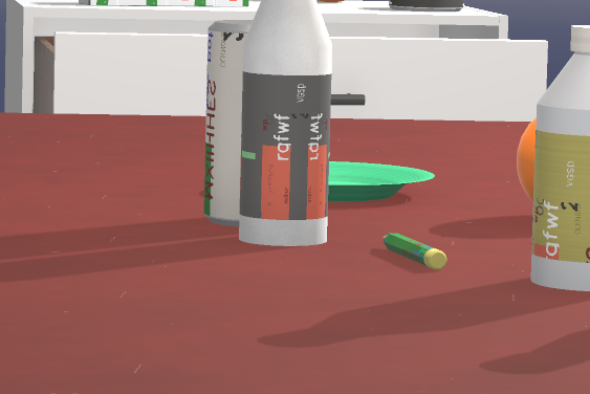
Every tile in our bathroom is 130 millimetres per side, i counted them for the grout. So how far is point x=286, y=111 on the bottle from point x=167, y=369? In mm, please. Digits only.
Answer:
395
